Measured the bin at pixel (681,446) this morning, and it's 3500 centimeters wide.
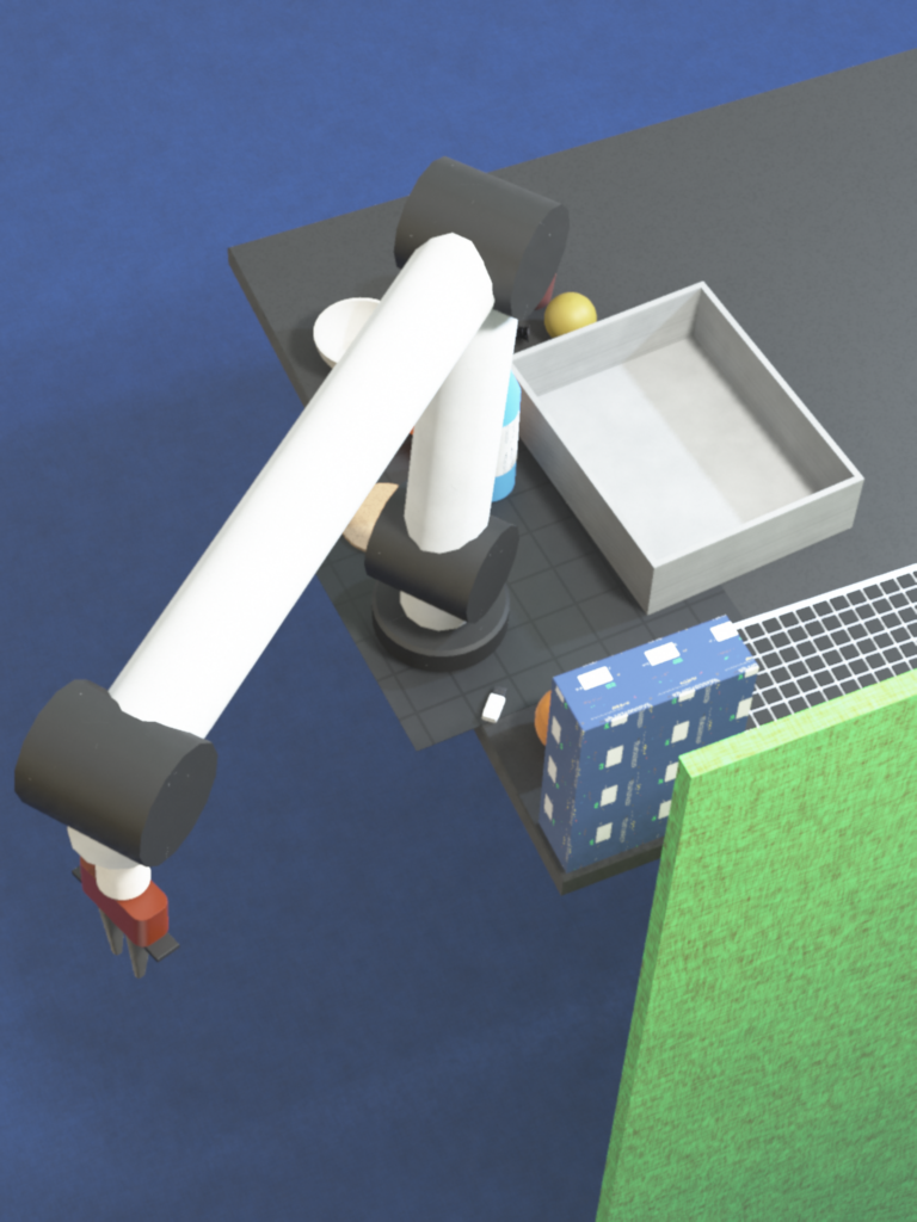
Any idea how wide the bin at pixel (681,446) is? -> I think there's been a mix-up: it looks like 26 centimeters, not 3500 centimeters.
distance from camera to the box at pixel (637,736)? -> It's about 203 centimeters away.
